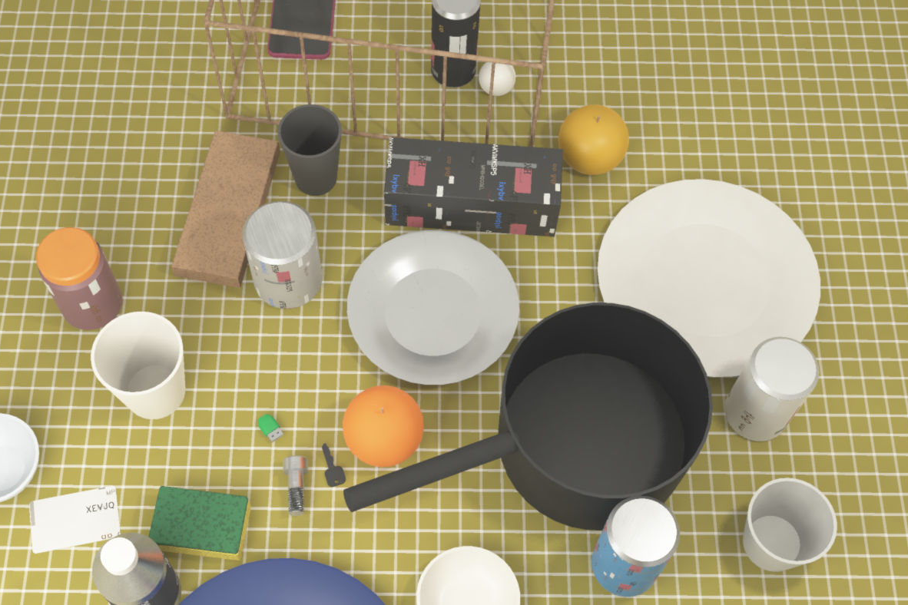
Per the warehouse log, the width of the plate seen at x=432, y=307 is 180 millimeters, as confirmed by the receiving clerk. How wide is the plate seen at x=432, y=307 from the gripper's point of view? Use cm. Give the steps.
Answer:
Physical size ≈ 18.0 cm (as stated)
So the width is 18.0 cm.
